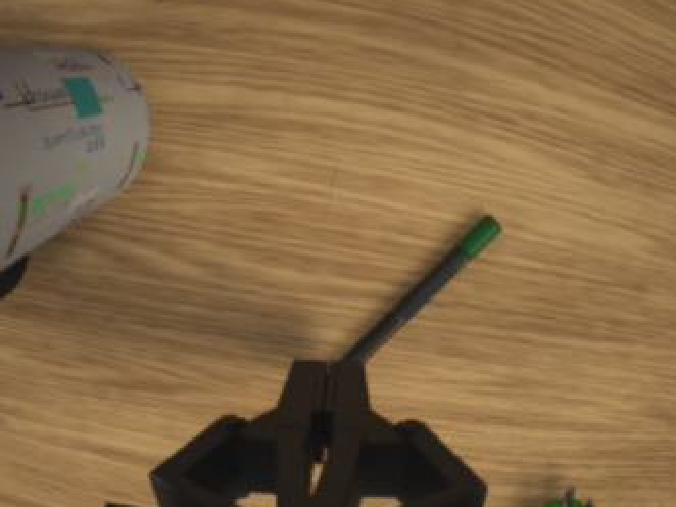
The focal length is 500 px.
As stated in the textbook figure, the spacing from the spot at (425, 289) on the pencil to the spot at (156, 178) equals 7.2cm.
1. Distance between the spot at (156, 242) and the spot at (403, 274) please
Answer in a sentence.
The Euclidean distance from the spot at (156, 242) to the spot at (403, 274) measures 6.4cm.
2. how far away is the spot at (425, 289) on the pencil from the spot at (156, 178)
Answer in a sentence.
Going straight from the spot at (425, 289) on the pencil to the spot at (156, 178) covers 7.2cm.
